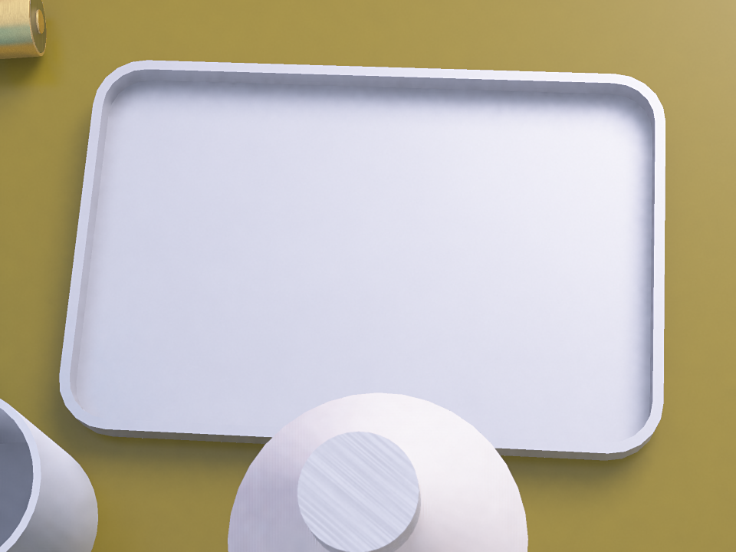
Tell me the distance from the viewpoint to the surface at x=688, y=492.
approximately 70 cm
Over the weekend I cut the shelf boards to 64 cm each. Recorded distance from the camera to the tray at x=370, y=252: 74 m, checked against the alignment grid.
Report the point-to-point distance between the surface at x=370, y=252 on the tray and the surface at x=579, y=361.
approximately 10.7 cm
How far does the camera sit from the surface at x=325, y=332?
approximately 73 cm
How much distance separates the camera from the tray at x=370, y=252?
I think there's been a mix-up: it looks like 74 cm, not 74 m.
